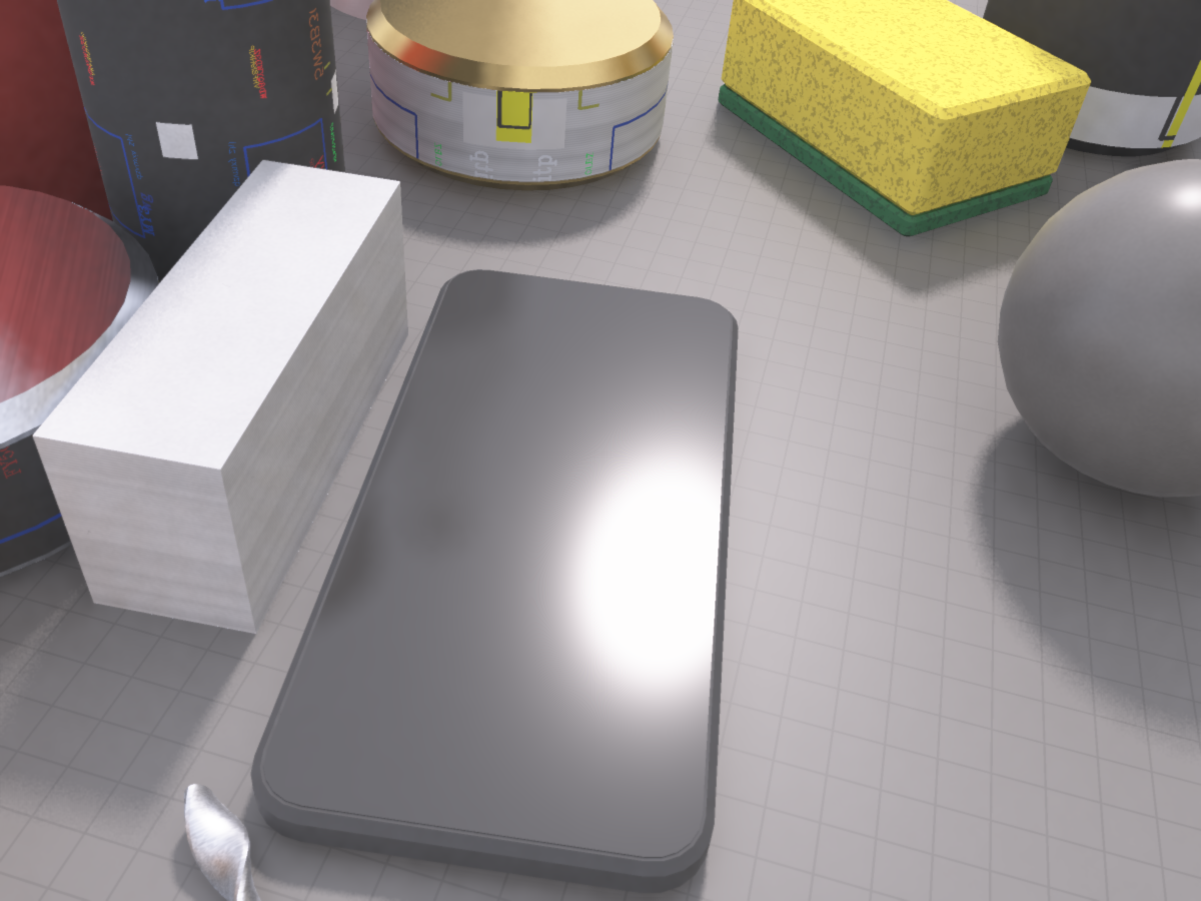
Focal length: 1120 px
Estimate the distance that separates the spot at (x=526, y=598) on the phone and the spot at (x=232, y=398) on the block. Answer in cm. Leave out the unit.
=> 5.8
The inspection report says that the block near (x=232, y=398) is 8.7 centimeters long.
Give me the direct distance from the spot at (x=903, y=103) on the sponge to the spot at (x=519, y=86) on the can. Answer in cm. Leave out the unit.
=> 9
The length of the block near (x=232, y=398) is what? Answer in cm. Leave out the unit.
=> 8.7
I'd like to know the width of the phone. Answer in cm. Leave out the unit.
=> 6.2
